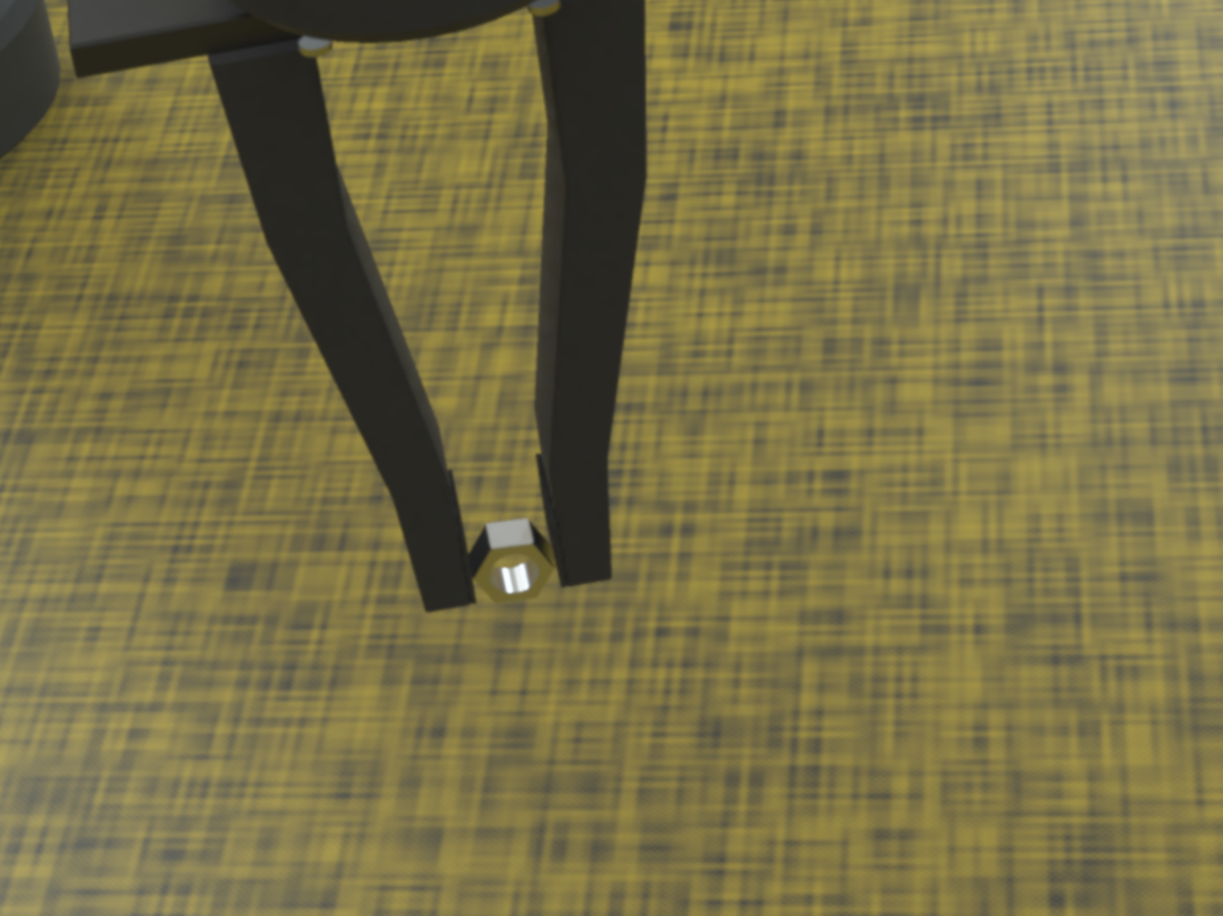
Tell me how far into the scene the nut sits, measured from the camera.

roughly 56.1cm

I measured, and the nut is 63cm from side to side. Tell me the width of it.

About 1.4cm, going by the photo. Is 63cm a typo?

